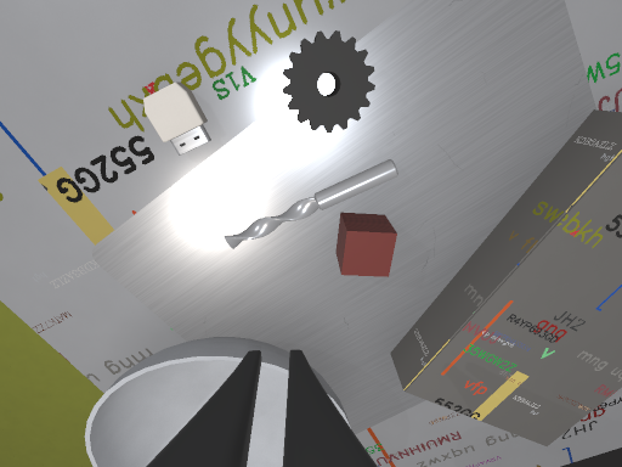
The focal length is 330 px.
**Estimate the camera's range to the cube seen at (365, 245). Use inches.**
7.4 in.

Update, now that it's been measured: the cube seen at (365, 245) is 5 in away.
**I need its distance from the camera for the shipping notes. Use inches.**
5 in.

